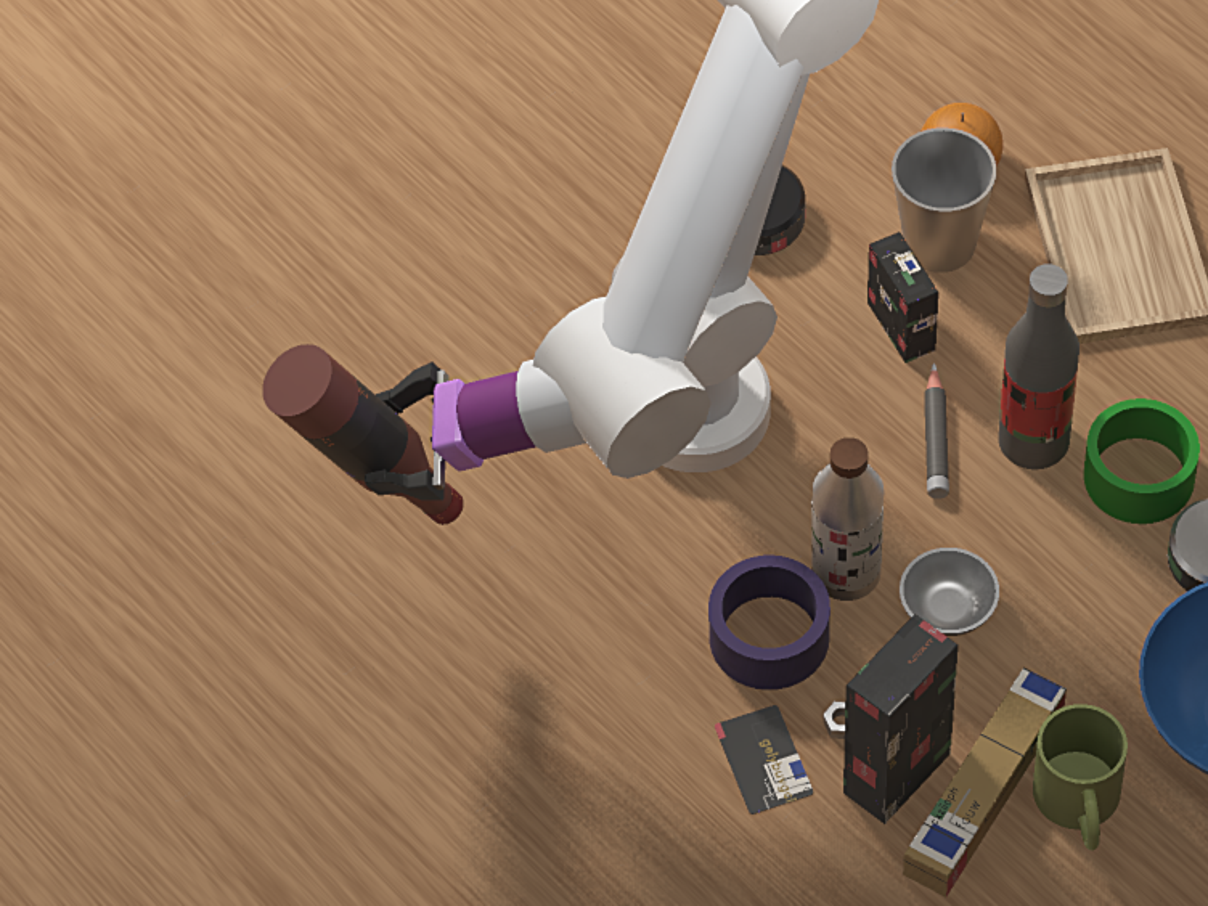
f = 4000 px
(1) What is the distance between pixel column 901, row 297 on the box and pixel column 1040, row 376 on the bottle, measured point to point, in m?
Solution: 0.17
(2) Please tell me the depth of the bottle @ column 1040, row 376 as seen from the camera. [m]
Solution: 3.22
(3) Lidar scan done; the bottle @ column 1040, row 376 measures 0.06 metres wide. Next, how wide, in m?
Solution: 0.06
